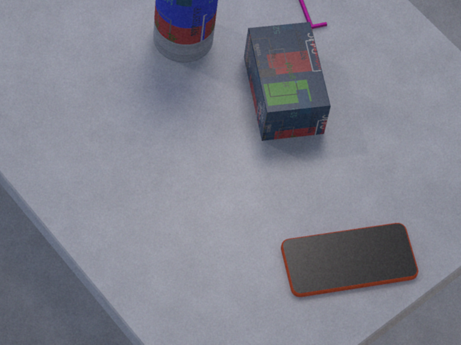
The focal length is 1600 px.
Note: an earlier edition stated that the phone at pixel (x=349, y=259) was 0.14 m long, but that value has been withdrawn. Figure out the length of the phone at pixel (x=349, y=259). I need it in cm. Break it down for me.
Depth ≈ 185.5 cm
Endpoints: (285, 269), (412, 249)
Size in the image = √((412 − 285)² + (269 − 249)²) = 129 px
True size = depth × size in the image / focal length = 185.5 × 129 / 1600 = 15.0 cm
